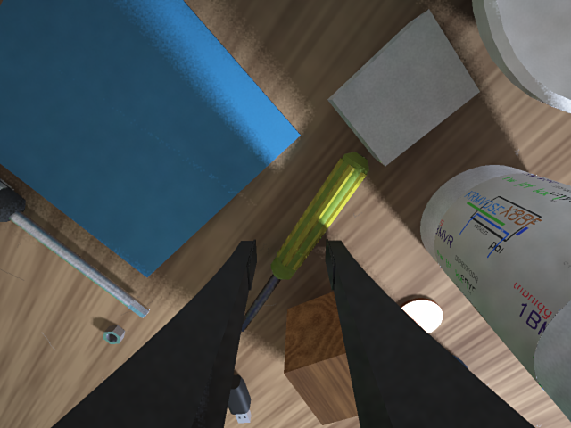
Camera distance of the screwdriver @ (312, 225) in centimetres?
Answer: ~11.8 centimetres
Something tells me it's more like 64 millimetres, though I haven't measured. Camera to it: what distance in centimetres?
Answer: ~11.8 centimetres
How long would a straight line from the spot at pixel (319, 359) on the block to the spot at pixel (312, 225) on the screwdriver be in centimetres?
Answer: ~5.6 centimetres
